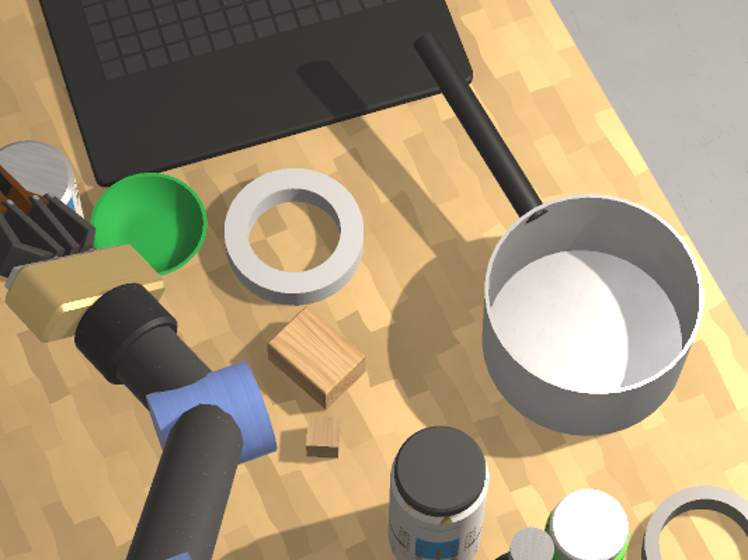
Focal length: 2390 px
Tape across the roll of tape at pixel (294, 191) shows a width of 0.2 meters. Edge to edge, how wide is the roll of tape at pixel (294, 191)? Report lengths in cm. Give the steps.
True span = 20.0 cm (as stated)
Answer: 20.0 cm
